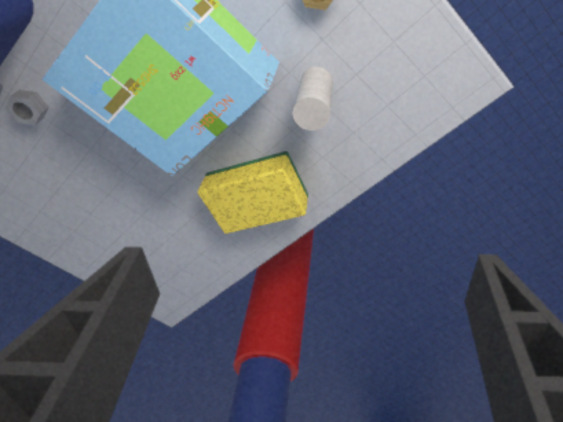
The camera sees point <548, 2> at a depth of 793 mm.
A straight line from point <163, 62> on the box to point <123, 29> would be 31 mm long.
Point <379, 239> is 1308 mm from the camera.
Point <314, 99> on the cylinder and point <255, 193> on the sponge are 124 mm apart.
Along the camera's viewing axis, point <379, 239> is 1308 mm out.
